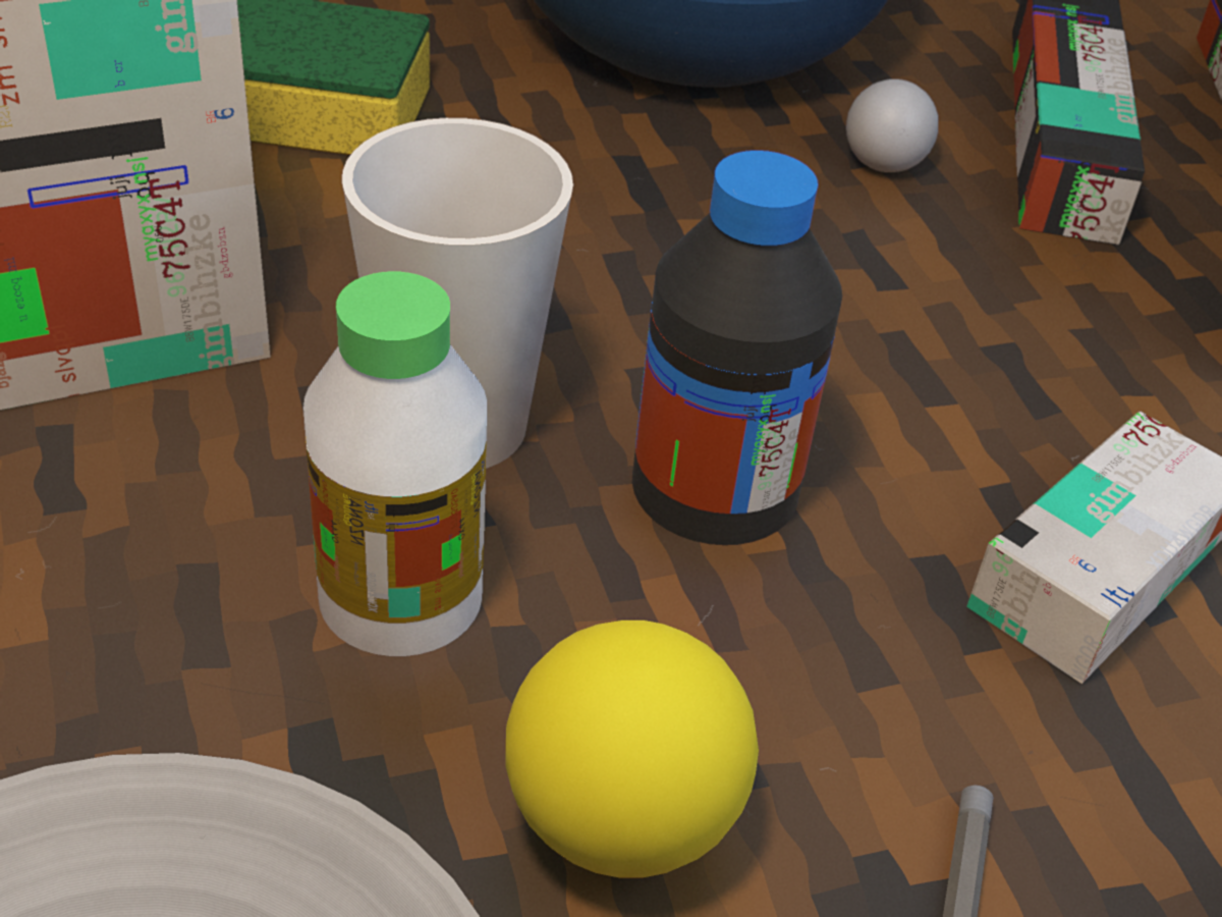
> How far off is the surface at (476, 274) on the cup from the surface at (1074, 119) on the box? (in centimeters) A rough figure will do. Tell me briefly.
Just about 32cm.
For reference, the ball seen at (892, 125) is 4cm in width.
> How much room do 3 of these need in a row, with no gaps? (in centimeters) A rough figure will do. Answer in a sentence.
That would be 12cm.
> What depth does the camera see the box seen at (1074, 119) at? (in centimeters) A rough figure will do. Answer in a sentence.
The depth is 69cm.
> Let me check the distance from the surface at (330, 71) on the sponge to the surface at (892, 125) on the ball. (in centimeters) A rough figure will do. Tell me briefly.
25cm
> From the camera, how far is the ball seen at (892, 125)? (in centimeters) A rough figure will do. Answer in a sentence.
It's 69cm away.
